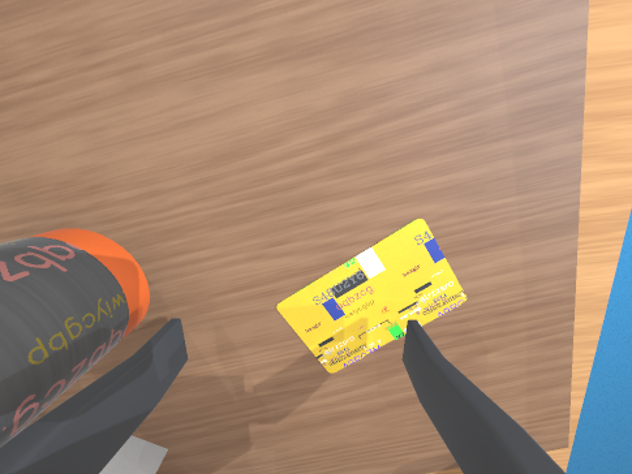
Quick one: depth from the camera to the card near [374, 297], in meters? 0.13
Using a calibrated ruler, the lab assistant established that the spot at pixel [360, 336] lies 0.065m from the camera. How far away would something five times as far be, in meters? 0.325
